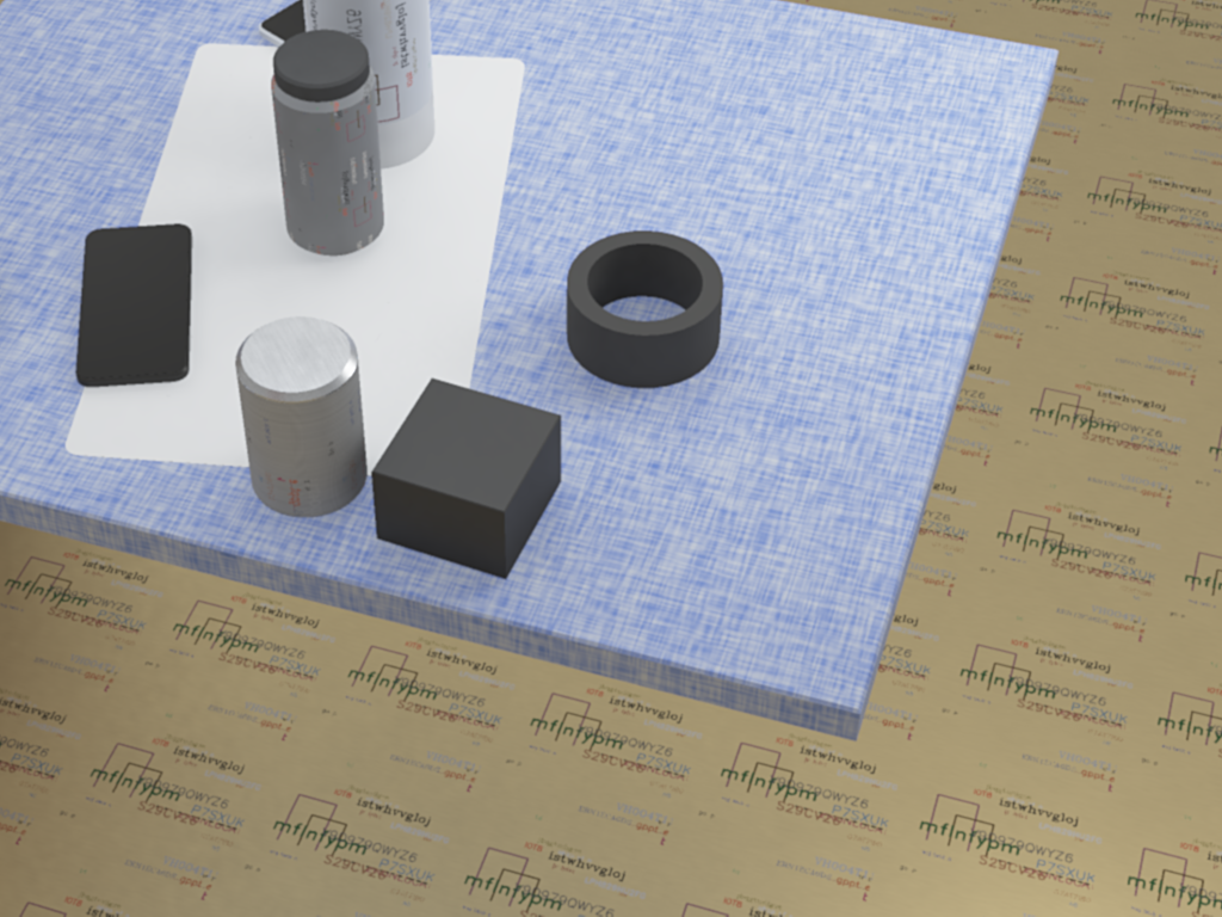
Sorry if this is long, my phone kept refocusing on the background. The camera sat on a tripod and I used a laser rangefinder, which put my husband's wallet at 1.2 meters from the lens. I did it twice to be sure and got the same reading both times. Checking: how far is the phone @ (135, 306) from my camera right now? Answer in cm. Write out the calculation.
Actual size ~ 7.5 cm
Endpoints: (80, 304), (190, 306)
Size in the image = sqrt((190 - 80)**2 + (306 - 304)**2) = 110 px
Focal length ~ 2360 px
Distance = focal length * actual size / size in the image = 2360 * 7.5 / 110 = 160.9 cm
